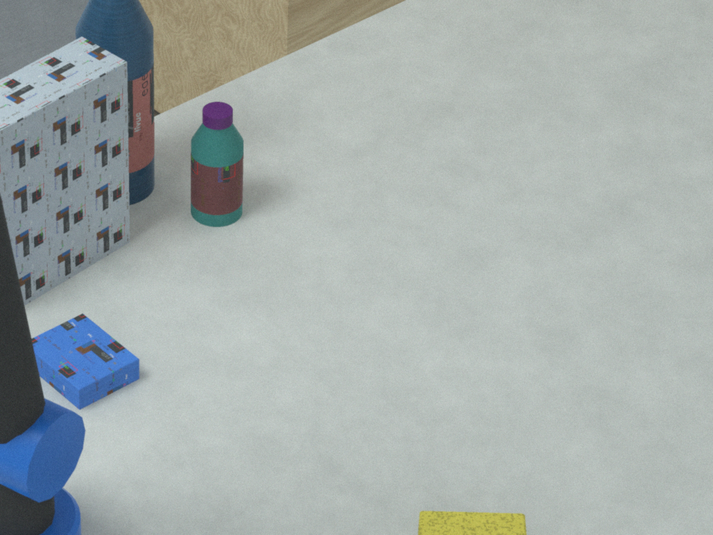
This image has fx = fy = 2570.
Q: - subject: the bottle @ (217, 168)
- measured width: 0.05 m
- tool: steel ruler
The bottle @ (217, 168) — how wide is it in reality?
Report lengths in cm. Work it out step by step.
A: Actual size = 5.0 cm (from the question)
There's nothing to calculate: the width is 5.0 cm.
